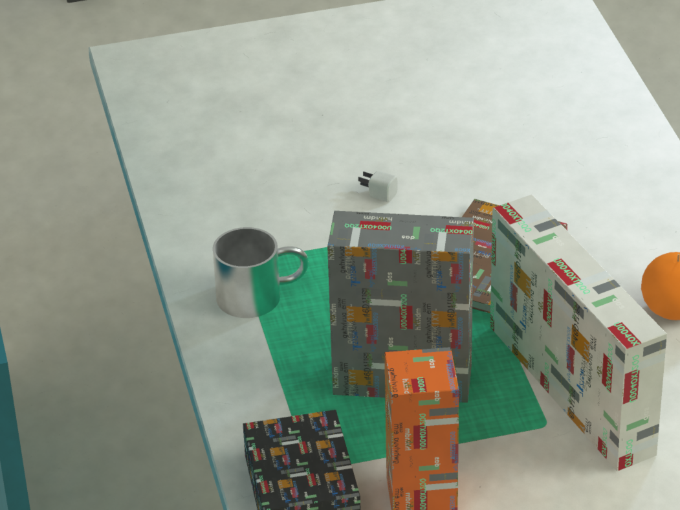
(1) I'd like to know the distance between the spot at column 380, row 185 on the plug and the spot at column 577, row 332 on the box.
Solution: 1.6 ft
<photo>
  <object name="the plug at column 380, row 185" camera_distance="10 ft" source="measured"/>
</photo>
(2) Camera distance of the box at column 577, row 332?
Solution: 8.7 ft
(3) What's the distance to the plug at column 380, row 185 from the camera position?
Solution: 10 ft
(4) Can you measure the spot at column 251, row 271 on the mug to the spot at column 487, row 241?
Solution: 1.1 ft
